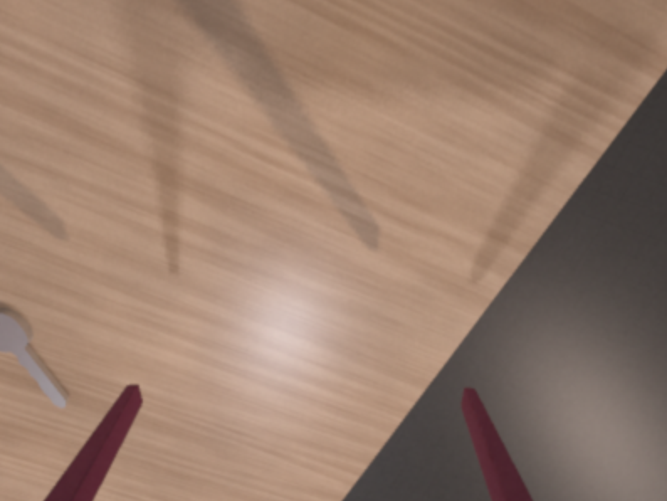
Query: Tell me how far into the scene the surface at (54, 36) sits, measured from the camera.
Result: 12.1cm
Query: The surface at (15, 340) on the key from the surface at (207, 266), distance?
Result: 8.4cm
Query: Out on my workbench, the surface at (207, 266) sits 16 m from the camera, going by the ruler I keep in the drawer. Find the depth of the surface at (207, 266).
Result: Roughly 15.5cm. The 16 m figure must have the wrong number or unit.
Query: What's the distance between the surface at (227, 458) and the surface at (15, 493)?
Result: 11.3cm
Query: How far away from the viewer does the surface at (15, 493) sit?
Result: 21.8cm
